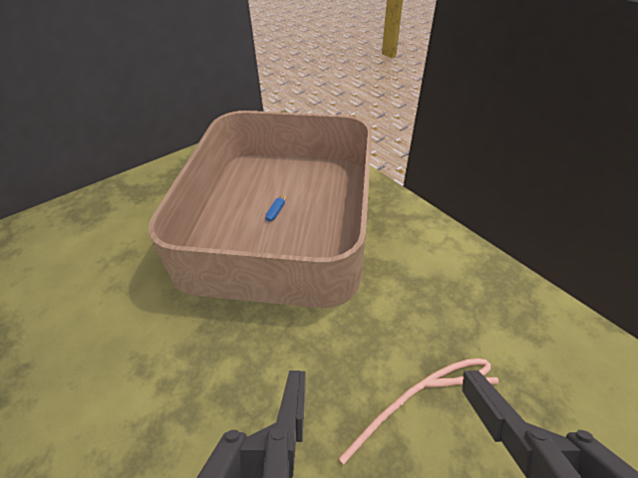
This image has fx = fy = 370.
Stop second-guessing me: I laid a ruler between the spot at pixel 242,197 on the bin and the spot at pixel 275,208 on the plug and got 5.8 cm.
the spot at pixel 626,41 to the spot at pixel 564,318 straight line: 46.9 cm
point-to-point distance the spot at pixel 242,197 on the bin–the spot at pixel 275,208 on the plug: 5.8 cm
